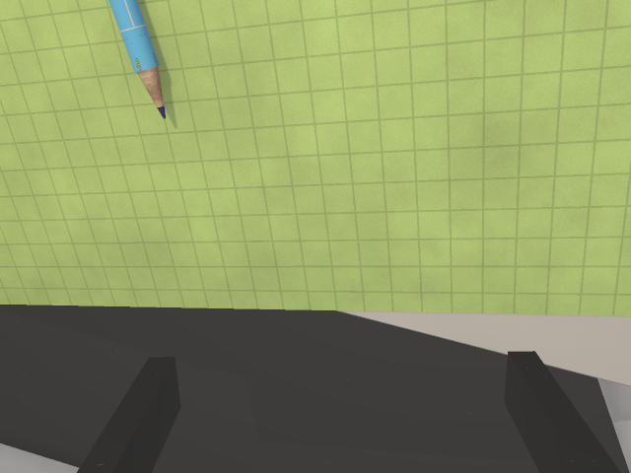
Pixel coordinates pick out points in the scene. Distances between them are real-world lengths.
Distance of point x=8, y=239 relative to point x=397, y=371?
0.86 m
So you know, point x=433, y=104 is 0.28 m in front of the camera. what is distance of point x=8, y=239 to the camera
0.378 m
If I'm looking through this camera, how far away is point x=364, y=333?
1.096 m
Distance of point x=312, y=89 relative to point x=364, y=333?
0.854 m
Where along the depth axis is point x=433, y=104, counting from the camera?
0.28 m
